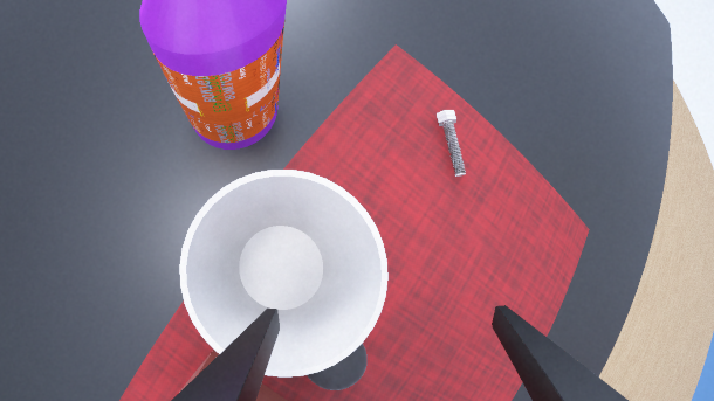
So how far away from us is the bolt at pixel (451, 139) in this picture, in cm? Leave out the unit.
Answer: 25.8
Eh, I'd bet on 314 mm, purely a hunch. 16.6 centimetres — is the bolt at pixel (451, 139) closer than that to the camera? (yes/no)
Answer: No.
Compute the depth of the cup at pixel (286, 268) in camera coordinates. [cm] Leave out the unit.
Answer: 21.5
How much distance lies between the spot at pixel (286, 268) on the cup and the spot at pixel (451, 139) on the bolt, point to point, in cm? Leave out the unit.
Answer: 16.5
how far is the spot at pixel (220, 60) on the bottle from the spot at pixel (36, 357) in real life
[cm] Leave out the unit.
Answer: 28.1
